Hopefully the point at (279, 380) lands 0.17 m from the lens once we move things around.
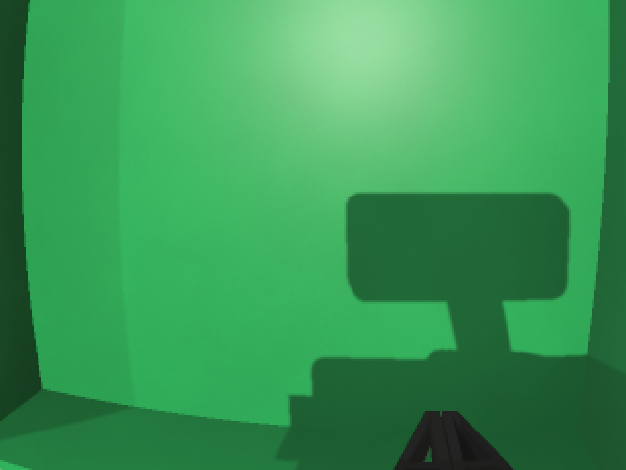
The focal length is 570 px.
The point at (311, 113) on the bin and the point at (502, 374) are 0.1 m apart.
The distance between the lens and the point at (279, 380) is 0.18 m.
